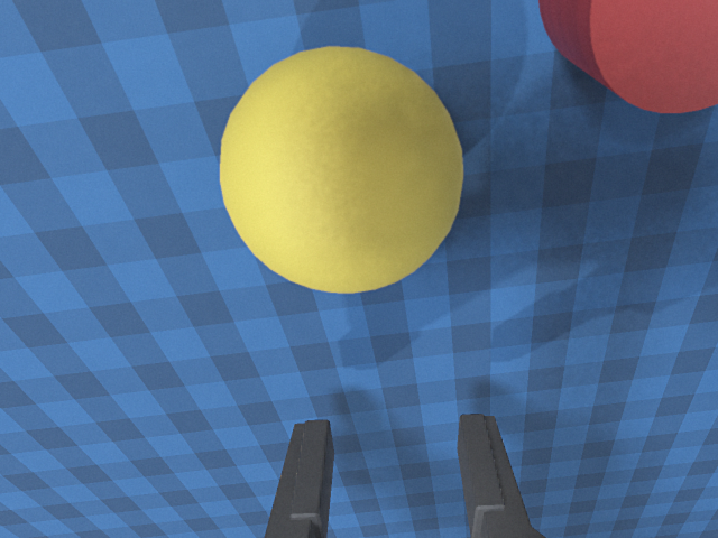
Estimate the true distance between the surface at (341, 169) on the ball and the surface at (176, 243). 6.7 cm.
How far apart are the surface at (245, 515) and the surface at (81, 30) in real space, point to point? 18 cm.
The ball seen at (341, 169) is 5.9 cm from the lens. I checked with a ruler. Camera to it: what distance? 5.9 cm.
